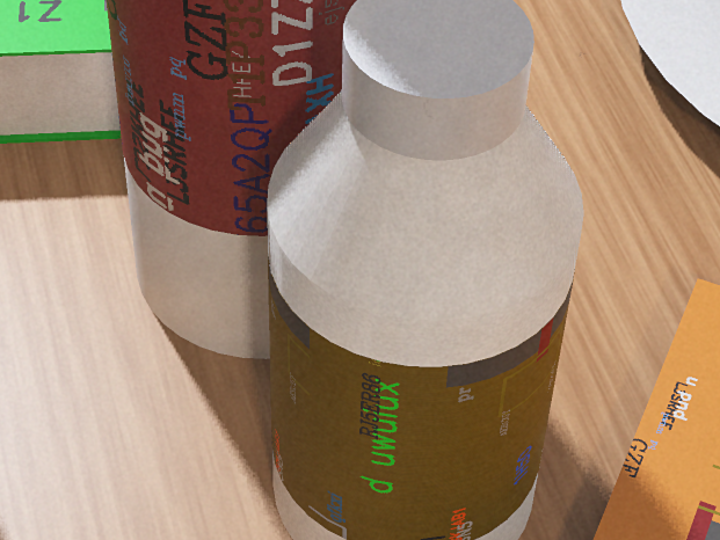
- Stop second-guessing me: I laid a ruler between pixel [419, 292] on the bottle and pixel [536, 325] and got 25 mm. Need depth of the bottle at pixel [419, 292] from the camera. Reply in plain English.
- Relative to the camera, the bottle at pixel [419, 292] sits at a depth of 270 mm.
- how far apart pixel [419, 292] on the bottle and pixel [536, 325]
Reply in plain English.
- In the real scene, pixel [419, 292] on the bottle and pixel [536, 325] are separated by 25 mm, point to point.
